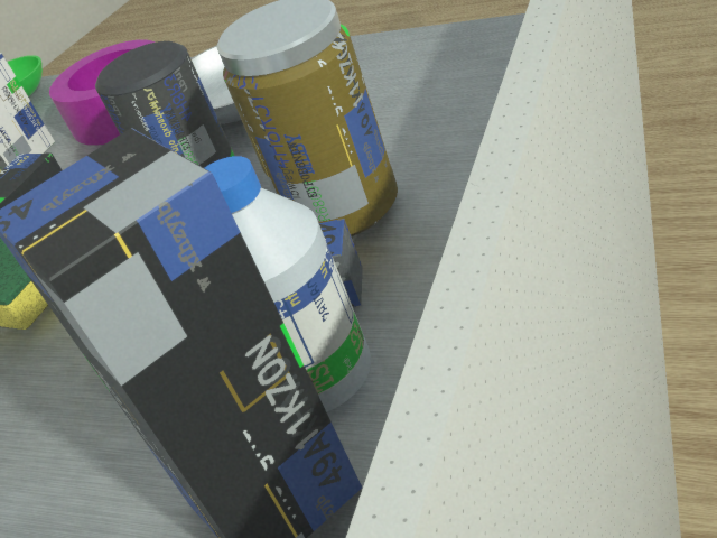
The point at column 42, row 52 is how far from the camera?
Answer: 3649 mm
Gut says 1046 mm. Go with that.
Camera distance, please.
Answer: 3649 mm
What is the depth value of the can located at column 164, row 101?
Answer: 627 mm
